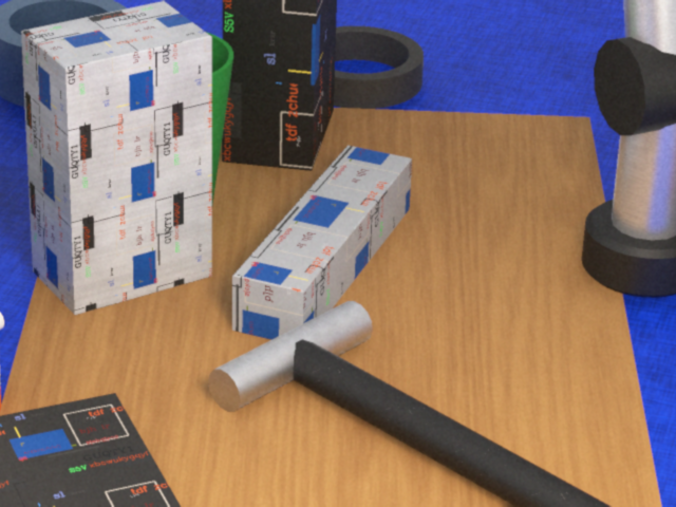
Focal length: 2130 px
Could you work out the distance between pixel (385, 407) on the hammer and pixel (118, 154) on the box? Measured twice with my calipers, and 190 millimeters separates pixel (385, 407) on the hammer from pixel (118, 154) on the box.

190 millimeters

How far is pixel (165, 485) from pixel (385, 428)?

111 millimeters

